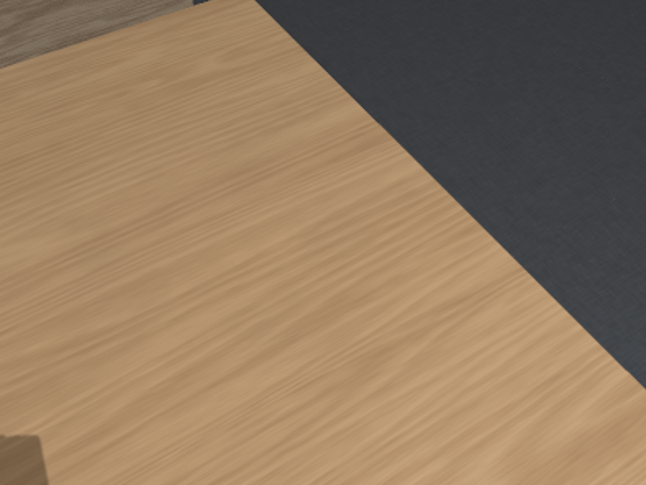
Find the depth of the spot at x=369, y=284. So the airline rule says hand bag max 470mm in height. Around 334mm.
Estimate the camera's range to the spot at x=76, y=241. I'd estimate 338mm.
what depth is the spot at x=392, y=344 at The spot at x=392, y=344 sits about 312mm away.
